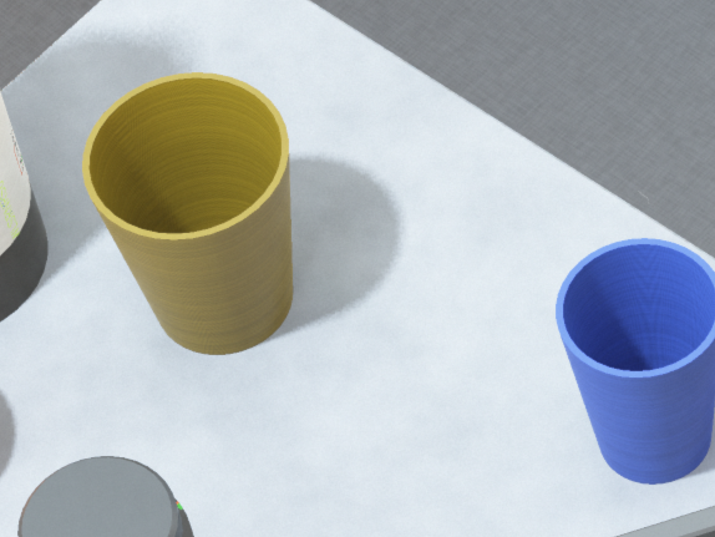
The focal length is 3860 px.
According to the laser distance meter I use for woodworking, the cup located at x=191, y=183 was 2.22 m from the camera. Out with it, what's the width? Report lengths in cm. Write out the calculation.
Depth = 222.0 cm (given)
Endpoints: (101, 216), (290, 211)
Span in pixels = √((290 − 101)² + (216 − 211)²) = 189 px
Actual span = depth × span in pixels ÷ focal length = 222.0 × 189 ÷ 3860 = 10.9 cm
